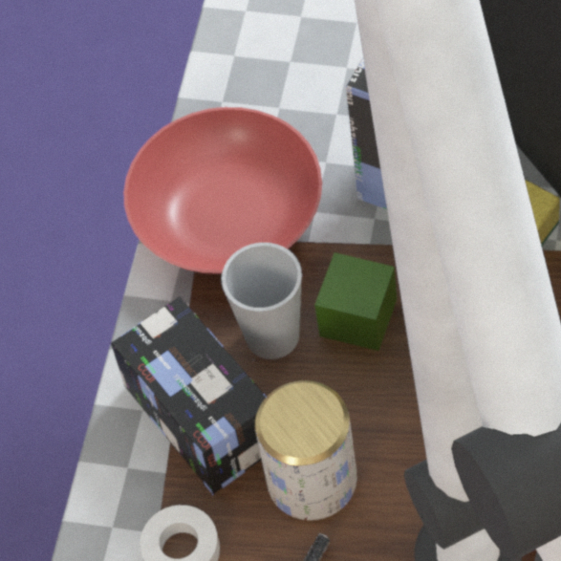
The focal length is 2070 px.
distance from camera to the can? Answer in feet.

Roughly 5.3 feet.

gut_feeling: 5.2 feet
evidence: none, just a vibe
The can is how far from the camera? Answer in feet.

The camera is 5.3 feet from the can.

